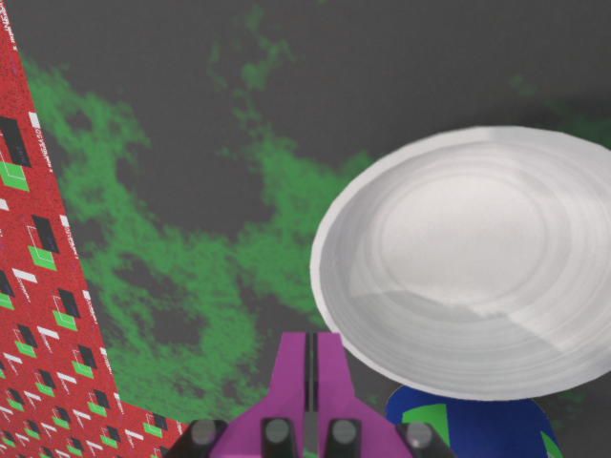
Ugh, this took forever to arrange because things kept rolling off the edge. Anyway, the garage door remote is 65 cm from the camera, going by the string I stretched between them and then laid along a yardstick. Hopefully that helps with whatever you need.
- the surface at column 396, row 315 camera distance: 13.3 cm
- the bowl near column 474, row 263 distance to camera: 12.2 cm
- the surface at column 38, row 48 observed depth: 13.1 cm
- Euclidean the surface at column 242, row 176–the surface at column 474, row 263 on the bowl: 9.4 cm
